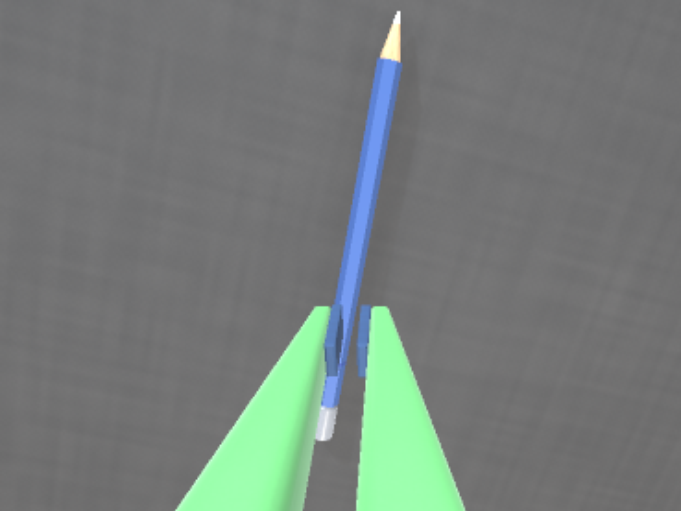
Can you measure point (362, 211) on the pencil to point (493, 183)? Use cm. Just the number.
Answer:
4.3
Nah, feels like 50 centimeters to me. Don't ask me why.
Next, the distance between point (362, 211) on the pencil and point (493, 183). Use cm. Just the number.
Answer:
4.3
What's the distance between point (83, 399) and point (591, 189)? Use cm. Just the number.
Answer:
18.7
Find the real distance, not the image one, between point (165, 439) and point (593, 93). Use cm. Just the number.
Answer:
18.7
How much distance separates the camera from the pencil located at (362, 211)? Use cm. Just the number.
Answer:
15.7
